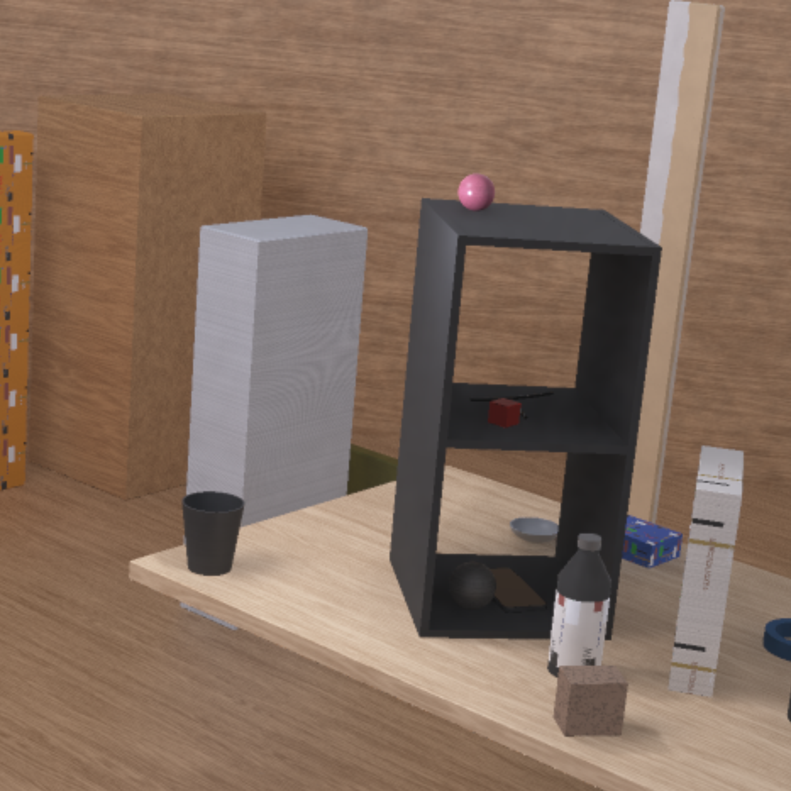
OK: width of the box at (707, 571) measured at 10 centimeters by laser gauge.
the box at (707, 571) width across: 10 centimeters
